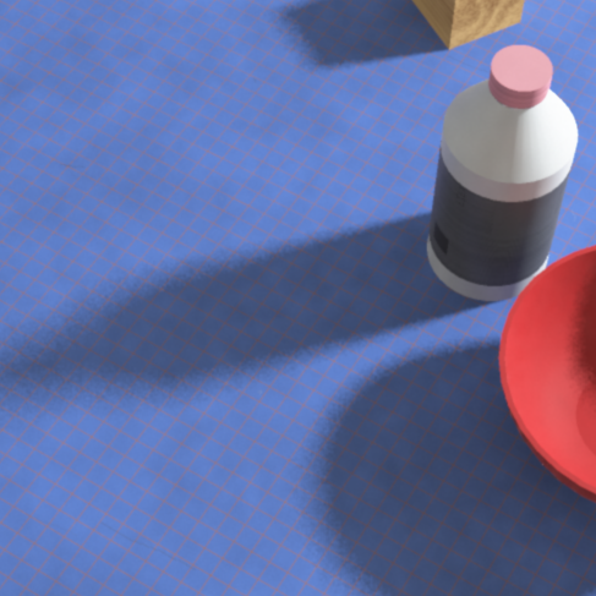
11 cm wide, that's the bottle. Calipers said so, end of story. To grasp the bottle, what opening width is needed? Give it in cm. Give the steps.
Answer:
Real size ~ 11.0 cm (from the question)
So the width is 11.0 cm.
